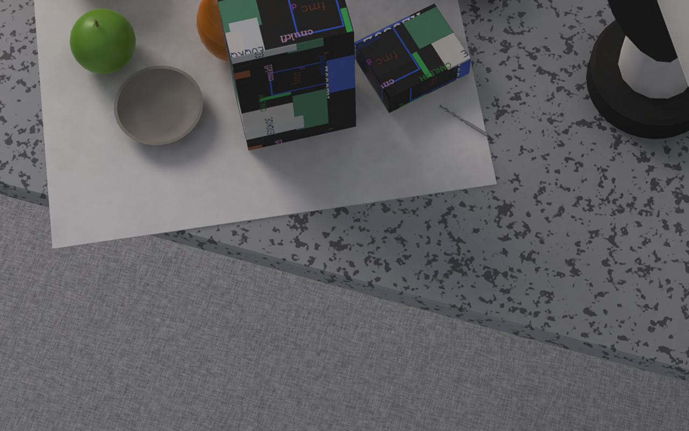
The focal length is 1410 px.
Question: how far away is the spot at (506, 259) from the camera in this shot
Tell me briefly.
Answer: The spot at (506, 259) sits about 124.7 centimeters away.

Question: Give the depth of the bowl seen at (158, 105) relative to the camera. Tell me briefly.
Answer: Close to 130.8 centimeters.

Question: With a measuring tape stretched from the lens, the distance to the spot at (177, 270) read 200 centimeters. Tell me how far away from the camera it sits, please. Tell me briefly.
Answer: That's 200 centimeters.

